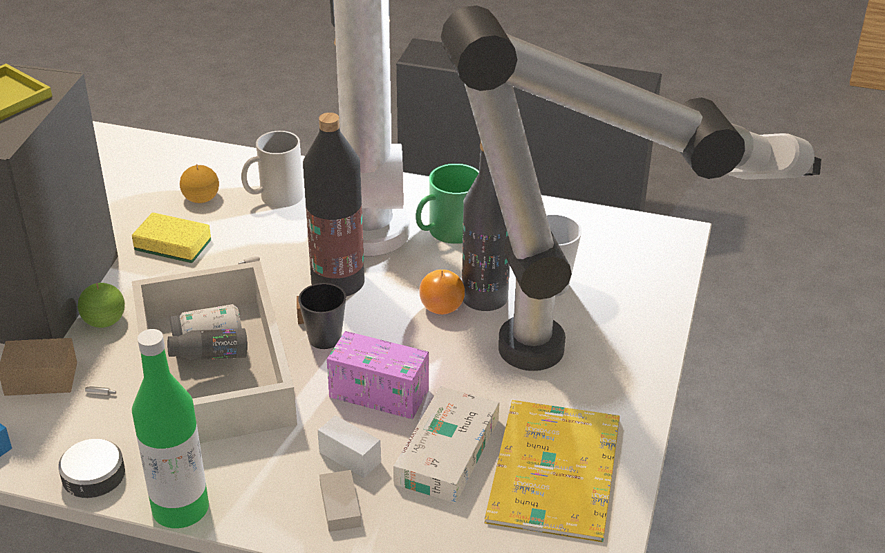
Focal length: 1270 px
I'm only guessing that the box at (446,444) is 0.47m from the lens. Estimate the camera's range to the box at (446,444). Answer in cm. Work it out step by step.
Real size ≈ 9.8 cm
Edges: (416, 428), (477, 459)
Apparent size = √((477 − 416)² + (459 − 428)²) = 68 px
Depth = focal length × real size / apparent size = 1270 × 9.8 / 68 = 183.0 cm
